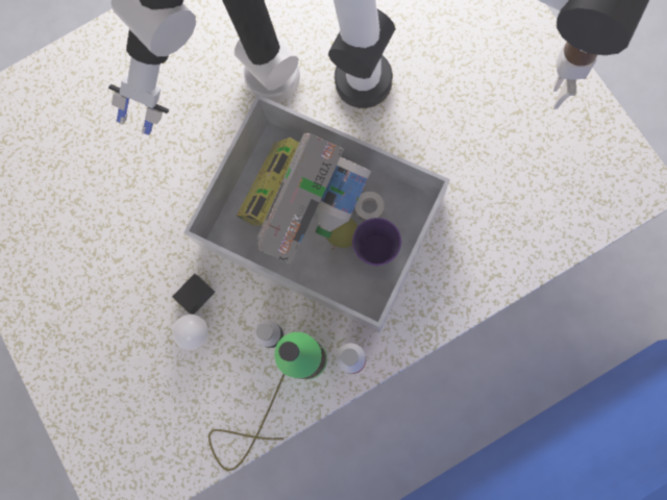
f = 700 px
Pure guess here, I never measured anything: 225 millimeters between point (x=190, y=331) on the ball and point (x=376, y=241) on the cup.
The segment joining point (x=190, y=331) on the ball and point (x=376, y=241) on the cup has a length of 398 millimeters.
